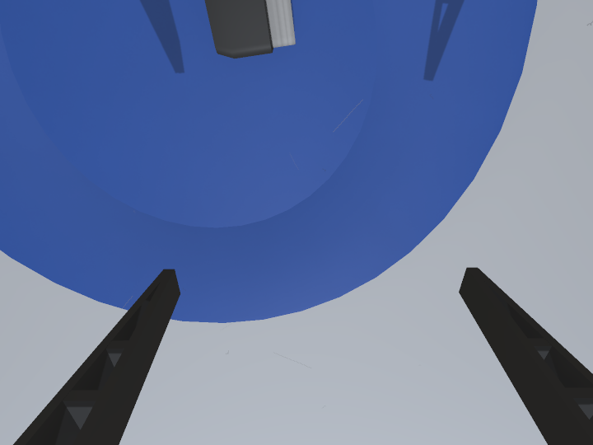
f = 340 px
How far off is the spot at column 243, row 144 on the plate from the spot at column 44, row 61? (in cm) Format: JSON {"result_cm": 8.5}
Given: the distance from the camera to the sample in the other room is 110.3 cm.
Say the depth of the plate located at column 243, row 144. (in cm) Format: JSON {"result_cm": 15.5}
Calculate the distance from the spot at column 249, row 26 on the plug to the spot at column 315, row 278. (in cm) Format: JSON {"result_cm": 12}
